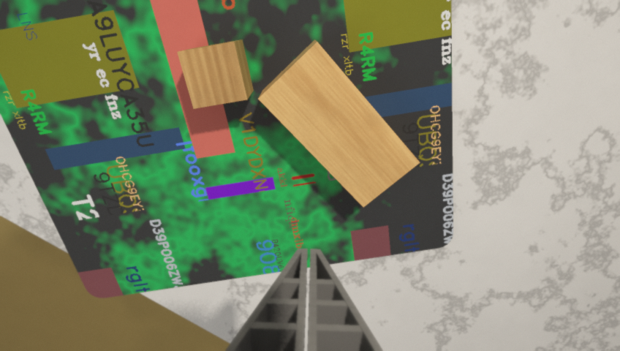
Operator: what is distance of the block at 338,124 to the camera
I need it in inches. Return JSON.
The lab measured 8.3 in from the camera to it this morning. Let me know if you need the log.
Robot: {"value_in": 8.3}
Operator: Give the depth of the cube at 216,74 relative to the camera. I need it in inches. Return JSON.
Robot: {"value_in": 7.8}
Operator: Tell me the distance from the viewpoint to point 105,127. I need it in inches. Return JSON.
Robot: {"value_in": 9.3}
